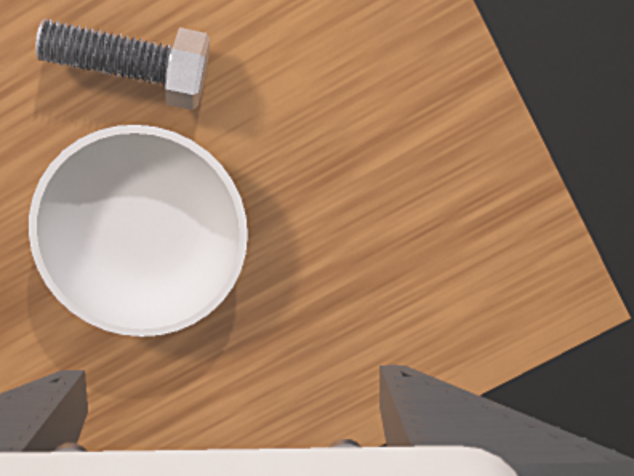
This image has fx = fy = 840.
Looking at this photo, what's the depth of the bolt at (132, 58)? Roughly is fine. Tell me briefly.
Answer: The bolt at (132, 58) is at a depth of 30 cm.
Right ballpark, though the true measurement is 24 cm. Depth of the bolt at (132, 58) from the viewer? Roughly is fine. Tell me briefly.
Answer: The z-distance from the camera to the bolt at (132, 58) is 24 cm.
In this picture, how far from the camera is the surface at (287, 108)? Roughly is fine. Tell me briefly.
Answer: In camera coordinates, the surface at (287, 108) has a depth of 26 cm.
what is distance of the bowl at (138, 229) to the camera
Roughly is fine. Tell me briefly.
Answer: Seen from the camera, the bowl at (138, 229) lies at a depth of 27 cm.
